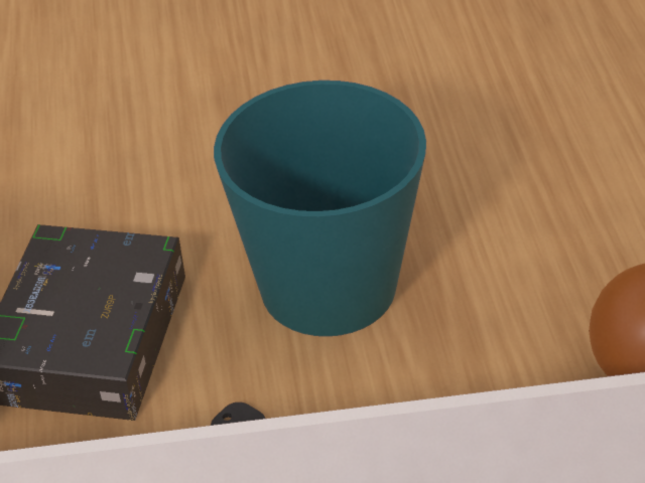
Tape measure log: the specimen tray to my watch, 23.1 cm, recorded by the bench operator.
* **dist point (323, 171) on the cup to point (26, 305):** 14.4 cm.
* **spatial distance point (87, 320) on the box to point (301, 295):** 9.1 cm.
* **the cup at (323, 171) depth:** 61.6 cm.
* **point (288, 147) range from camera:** 60.5 cm.
